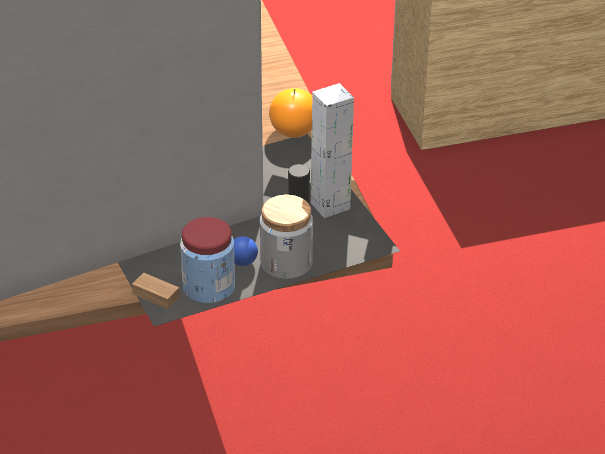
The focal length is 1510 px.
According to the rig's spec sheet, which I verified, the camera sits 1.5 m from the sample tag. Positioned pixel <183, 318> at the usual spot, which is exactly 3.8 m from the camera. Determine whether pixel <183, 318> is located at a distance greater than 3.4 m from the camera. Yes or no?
Yes.
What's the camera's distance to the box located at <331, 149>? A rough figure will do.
Approx. 2.8 m.
